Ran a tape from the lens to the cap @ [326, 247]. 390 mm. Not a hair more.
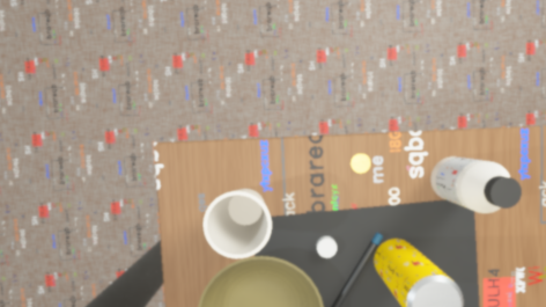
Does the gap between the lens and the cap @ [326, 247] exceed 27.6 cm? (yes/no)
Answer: Yes
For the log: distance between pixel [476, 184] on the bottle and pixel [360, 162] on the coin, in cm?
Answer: 11.3 cm
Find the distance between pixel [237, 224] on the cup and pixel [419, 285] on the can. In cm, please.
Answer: 18.3 cm
